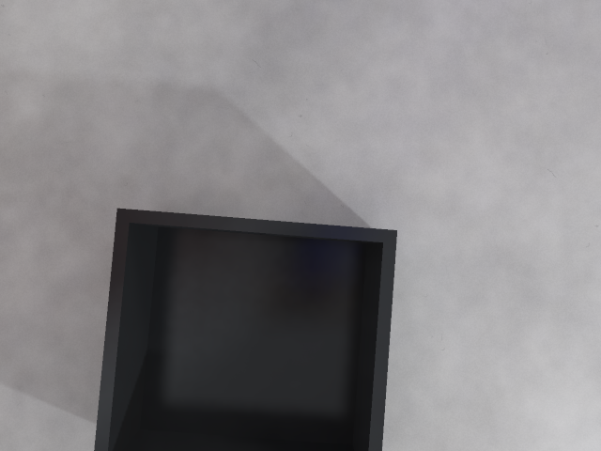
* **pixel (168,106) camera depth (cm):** 29.6
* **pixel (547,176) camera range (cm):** 29.9
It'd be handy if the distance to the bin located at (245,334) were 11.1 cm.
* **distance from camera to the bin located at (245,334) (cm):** 28.8
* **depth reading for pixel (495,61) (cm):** 30.1
